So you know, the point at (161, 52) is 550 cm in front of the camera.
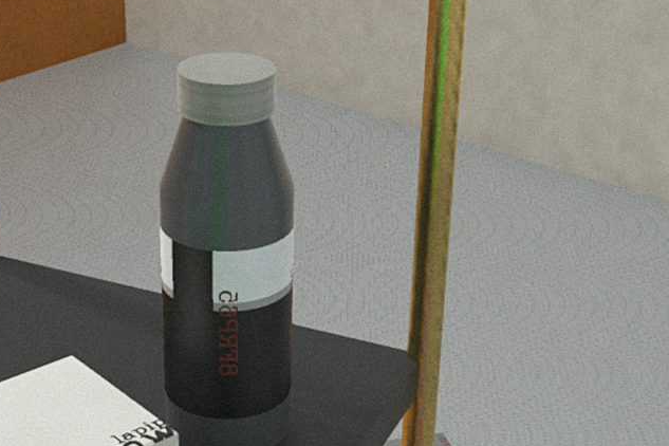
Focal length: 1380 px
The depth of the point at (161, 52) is 550 cm.
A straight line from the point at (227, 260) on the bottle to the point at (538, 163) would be 404.2 cm long.
